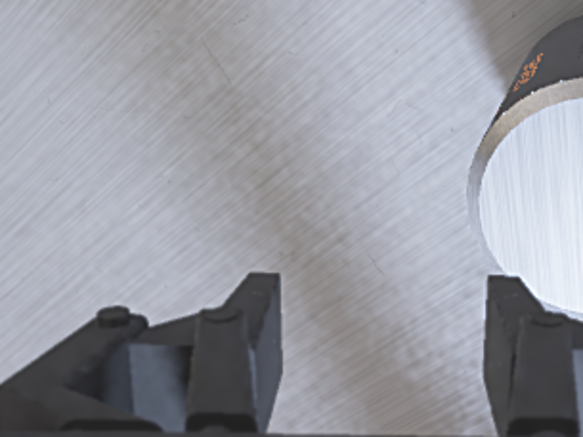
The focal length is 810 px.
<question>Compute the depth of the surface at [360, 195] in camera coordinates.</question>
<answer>Close to 353 millimetres.</answer>
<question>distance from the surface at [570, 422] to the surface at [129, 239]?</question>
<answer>Roughly 340 millimetres in a straight line.</answer>
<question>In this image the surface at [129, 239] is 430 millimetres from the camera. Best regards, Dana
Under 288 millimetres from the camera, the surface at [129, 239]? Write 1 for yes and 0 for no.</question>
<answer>0</answer>
